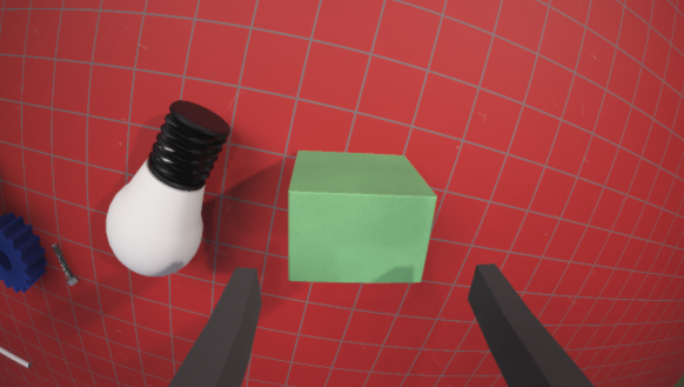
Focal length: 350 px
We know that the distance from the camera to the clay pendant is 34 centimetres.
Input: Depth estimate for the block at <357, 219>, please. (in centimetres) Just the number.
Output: 11
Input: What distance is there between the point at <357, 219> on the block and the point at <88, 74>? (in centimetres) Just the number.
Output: 14
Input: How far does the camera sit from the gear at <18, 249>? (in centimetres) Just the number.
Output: 14
